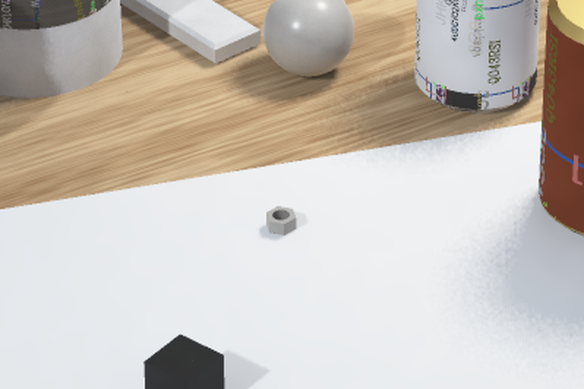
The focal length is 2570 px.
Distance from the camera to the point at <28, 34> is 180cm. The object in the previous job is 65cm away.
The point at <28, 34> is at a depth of 180cm.
